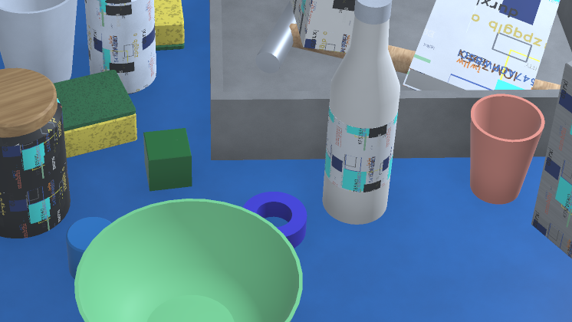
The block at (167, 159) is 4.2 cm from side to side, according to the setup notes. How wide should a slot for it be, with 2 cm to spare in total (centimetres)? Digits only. 6.2
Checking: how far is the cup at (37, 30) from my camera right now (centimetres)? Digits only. 123.7
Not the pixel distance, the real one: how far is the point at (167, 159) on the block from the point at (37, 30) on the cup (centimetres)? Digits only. 19
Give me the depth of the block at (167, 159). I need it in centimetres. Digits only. 117.2
